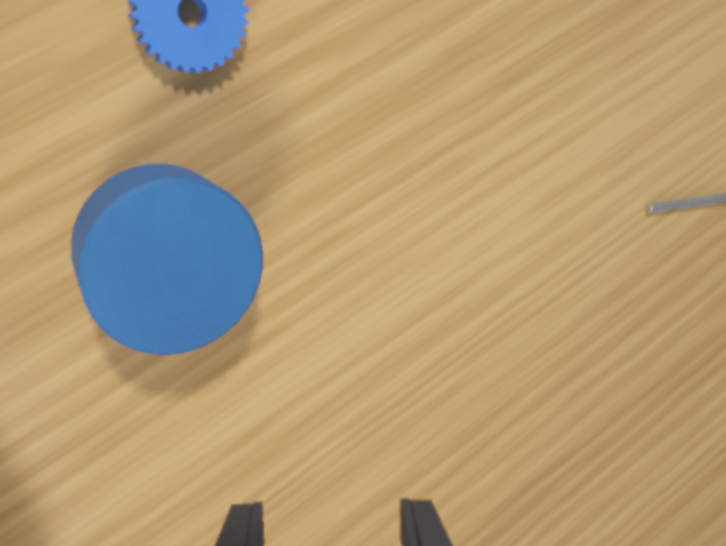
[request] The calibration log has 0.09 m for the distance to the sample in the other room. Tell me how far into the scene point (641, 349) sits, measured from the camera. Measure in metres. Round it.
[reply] 0.31
